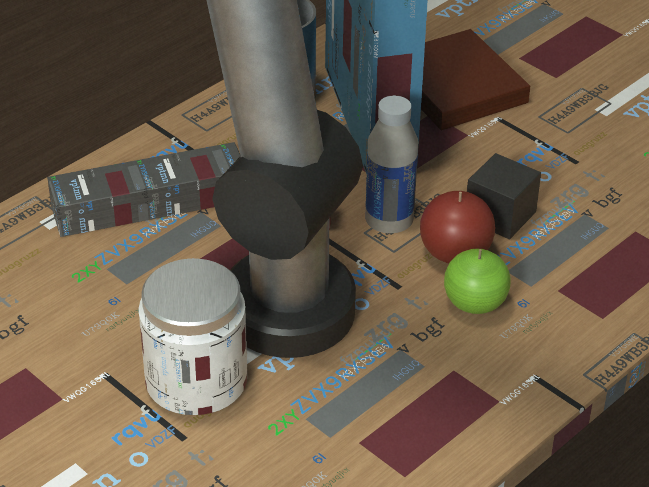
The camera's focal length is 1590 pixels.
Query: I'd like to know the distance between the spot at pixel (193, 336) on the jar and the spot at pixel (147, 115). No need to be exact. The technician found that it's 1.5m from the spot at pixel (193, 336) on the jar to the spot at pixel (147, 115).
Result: 1.5m
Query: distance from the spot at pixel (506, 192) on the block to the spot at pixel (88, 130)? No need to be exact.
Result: 1.4m
